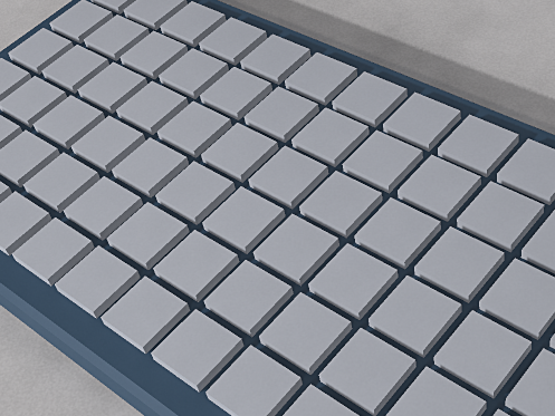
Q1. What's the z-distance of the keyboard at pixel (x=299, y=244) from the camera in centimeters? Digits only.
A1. 24.5

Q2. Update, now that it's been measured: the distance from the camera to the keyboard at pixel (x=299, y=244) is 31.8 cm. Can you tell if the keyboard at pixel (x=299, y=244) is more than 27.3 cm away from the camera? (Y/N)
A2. Y

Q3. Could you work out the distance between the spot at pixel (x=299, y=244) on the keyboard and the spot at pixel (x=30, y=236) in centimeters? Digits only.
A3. 10.3

